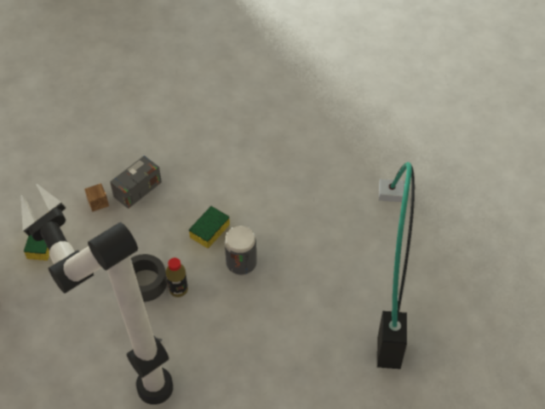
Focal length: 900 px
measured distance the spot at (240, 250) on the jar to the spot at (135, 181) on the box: 0.4 metres
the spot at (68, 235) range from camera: 2.3 metres
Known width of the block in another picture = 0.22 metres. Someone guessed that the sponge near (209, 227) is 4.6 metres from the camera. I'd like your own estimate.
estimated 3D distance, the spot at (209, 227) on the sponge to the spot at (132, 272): 0.6 metres
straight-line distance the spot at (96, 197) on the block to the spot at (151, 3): 0.8 metres
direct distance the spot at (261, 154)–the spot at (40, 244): 0.6 metres
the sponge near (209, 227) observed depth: 2.3 metres
